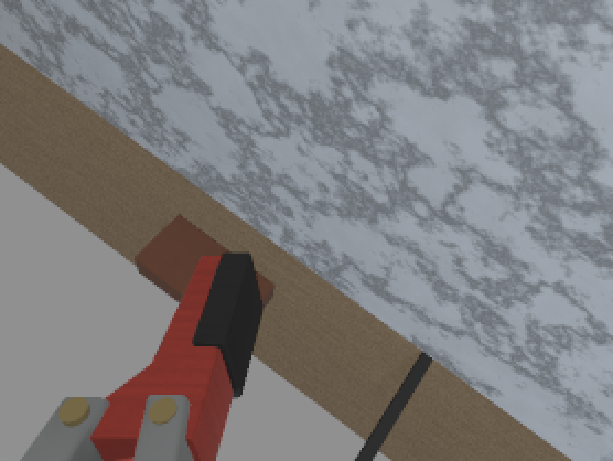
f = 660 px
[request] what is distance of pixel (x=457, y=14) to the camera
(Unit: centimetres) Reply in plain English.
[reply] It's roughly 32.4 centimetres from the lens.
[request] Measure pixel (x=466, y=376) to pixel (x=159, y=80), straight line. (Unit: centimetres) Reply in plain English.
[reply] Just about 41.8 centimetres.
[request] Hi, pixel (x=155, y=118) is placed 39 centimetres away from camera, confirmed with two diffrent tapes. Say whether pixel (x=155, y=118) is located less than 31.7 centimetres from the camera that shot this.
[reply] no
